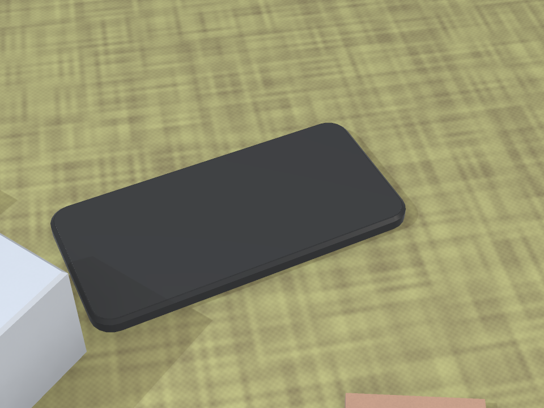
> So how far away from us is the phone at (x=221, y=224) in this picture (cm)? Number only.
42
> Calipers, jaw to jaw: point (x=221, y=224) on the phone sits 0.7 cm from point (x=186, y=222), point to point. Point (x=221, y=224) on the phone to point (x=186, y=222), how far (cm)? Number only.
0.7
